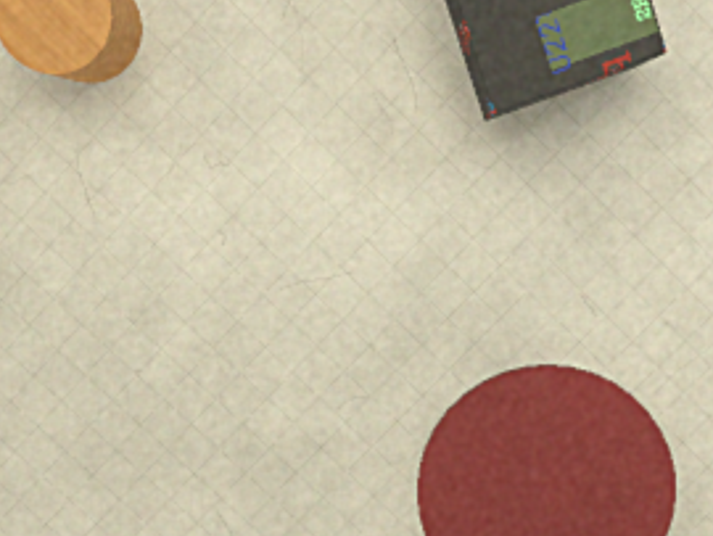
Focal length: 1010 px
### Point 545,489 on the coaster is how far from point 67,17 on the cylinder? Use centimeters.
around 22.9 cm

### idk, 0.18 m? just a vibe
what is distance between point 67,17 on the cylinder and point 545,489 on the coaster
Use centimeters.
around 22.9 cm

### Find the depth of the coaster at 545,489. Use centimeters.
around 36.4 cm

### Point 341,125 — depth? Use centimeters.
around 36 cm

